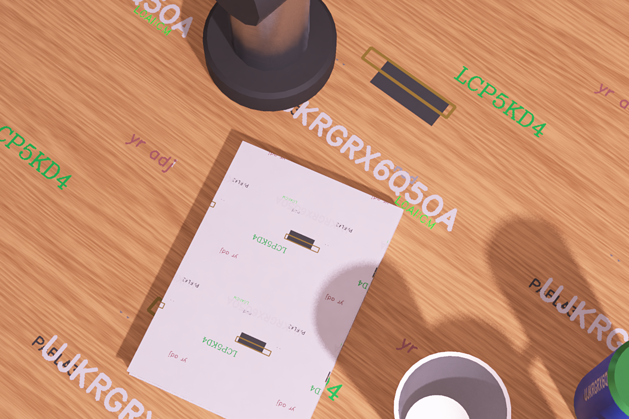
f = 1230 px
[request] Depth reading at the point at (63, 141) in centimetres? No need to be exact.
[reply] 107 centimetres
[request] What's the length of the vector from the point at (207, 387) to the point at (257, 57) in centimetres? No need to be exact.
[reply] 28 centimetres
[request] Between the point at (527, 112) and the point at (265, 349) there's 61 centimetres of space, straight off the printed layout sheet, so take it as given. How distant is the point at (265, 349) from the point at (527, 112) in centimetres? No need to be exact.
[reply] 61 centimetres
